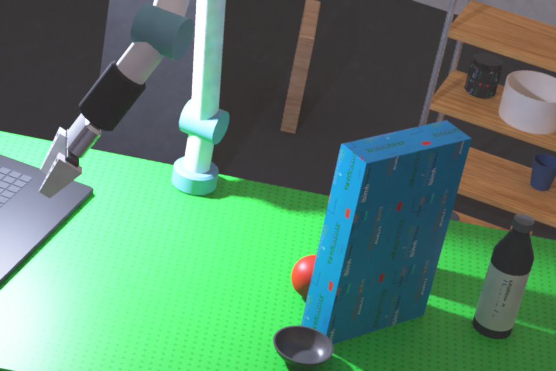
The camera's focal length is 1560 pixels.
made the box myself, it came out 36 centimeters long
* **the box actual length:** 36 centimeters
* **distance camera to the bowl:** 249 centimeters
